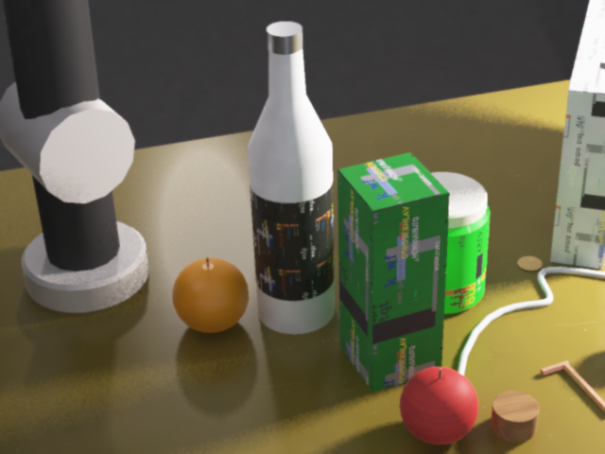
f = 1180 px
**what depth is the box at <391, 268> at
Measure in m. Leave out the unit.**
0.991

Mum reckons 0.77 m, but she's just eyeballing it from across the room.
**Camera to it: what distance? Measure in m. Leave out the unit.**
0.991

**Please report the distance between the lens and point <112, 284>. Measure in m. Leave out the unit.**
1.161

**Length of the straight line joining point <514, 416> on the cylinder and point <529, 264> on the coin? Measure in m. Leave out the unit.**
0.256

